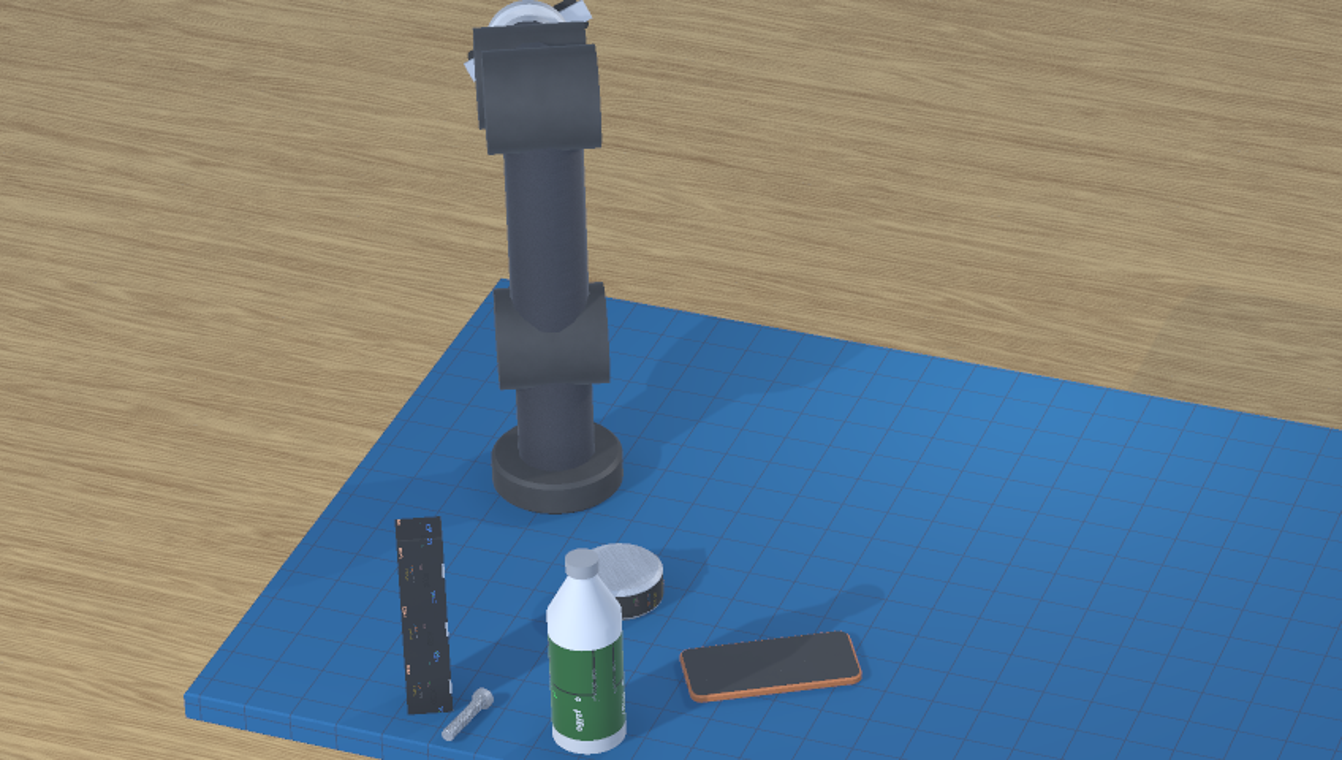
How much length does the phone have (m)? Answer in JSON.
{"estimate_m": 0.16}

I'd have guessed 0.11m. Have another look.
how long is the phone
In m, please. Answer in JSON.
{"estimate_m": 0.16}

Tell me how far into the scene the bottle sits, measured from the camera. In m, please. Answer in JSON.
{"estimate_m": 4.63}

